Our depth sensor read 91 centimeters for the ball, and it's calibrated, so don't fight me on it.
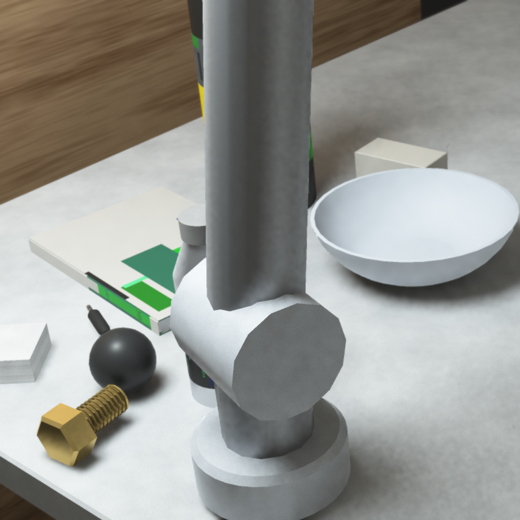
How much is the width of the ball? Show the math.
Depth = 91.0 cm (as stated)
Endpoints: (90, 351), (155, 367)
Apparent span = sqrt((155 - 90)^2 + (367 - 351)^2) = 67 px
Focal length ≈ 1130 px
True span = depth * apparent span / focal length = 91.0 * 67 / 1130 = 5.4 cm
